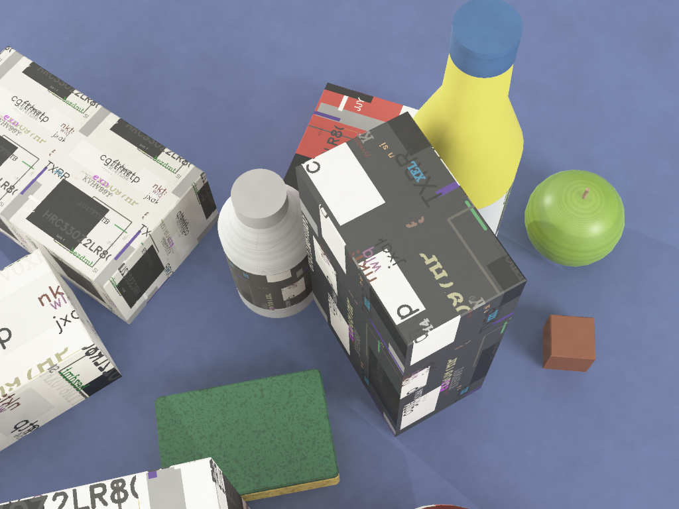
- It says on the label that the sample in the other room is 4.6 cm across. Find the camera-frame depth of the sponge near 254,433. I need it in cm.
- 52.2 cm
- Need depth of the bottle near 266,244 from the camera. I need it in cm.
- 49.7 cm
